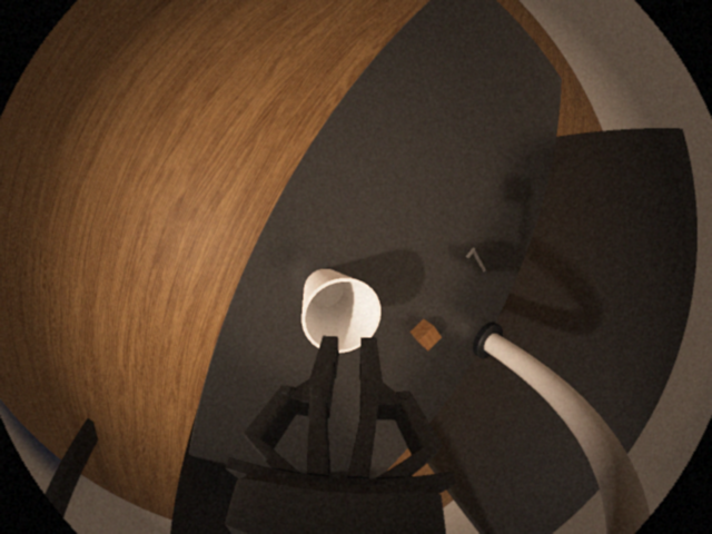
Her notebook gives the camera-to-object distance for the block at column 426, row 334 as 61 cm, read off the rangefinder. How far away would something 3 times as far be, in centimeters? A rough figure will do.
183 cm
